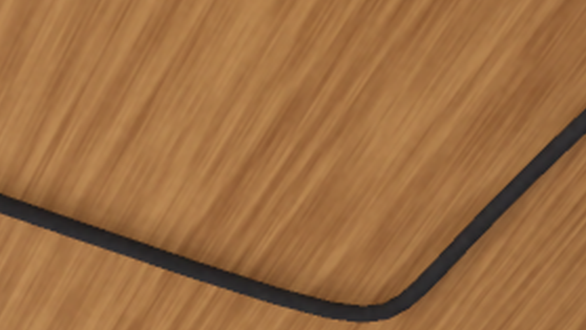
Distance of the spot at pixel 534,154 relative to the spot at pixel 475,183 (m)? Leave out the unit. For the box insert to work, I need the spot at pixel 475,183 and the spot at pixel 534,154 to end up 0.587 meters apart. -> 0.018
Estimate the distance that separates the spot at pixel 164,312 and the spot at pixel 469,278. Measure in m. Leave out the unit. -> 0.087
